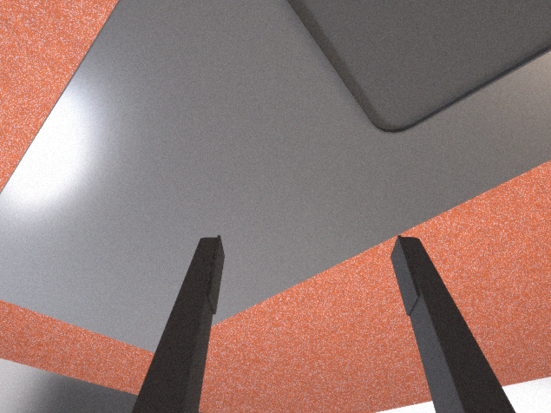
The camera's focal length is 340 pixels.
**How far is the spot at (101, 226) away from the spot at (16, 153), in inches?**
~55.4 in

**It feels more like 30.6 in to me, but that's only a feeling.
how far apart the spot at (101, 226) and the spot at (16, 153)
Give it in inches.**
~55.4 in

